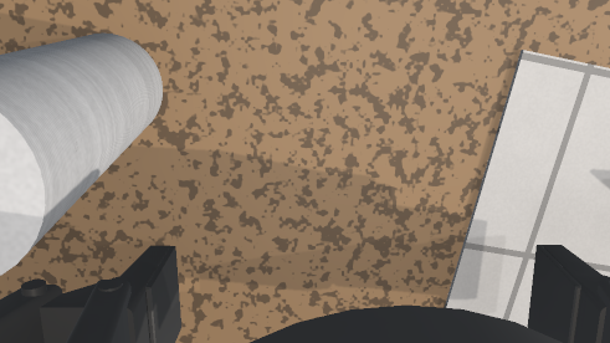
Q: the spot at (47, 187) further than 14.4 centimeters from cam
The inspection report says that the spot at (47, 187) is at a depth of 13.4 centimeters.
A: Nope.
